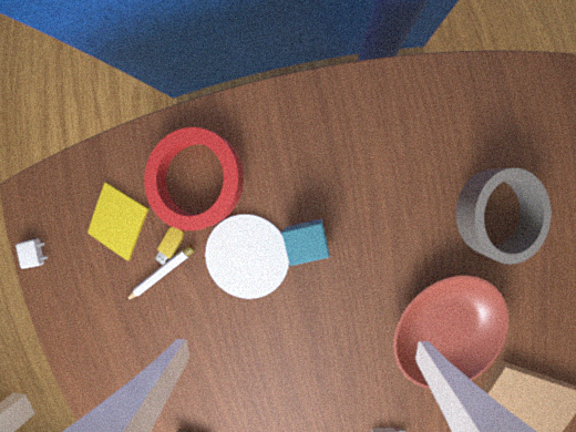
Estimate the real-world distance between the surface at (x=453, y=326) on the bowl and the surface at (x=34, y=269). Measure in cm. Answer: 57.3 cm
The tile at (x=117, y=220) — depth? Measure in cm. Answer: 35.9 cm
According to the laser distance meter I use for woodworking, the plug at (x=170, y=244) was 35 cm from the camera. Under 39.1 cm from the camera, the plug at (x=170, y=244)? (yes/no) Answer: yes
